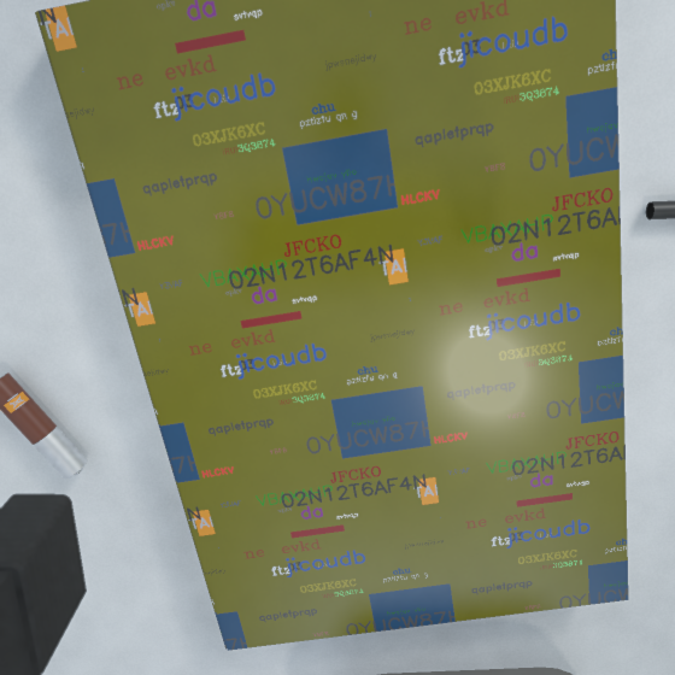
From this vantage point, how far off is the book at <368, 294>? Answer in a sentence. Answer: In camera coordinates, the book at <368, 294> has a depth of 19.4 cm.
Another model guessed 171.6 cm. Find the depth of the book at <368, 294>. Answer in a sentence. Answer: The z-distance from the camera to the book at <368, 294> is 19.4 cm.
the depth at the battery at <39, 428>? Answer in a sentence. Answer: Seen from the camera, the battery at <39, 428> lies at a depth of 22.2 cm.
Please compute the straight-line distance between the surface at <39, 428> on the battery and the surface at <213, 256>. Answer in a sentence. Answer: Between the surface at <39, 428> on the battery and the surface at <213, 256>, the distance is 9.6 cm.
